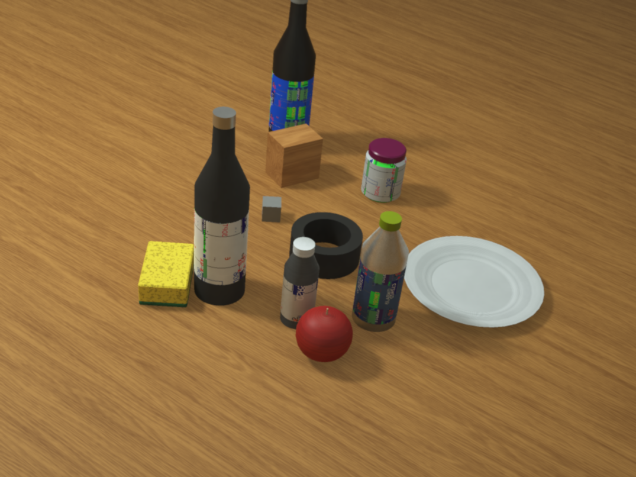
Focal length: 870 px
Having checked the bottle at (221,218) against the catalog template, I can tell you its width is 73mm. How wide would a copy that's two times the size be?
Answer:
That would be 146mm.
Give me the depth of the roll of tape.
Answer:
The depth is 1423mm.
